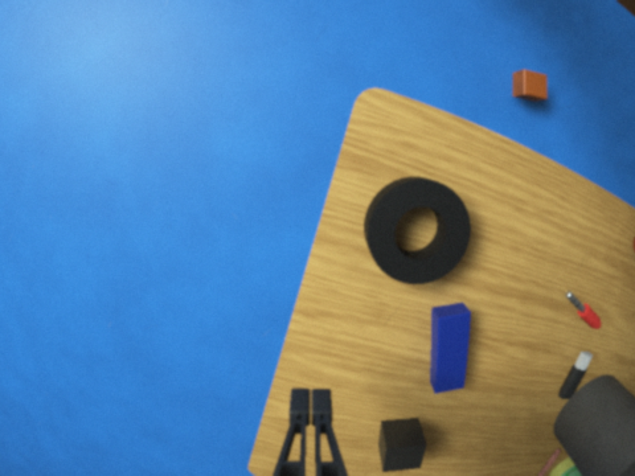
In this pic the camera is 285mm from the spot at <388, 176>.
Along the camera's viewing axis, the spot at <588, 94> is 257mm out.
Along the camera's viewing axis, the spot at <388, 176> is 285mm out.
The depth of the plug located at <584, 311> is 303mm.
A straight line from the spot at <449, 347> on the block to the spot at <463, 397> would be 103mm long.
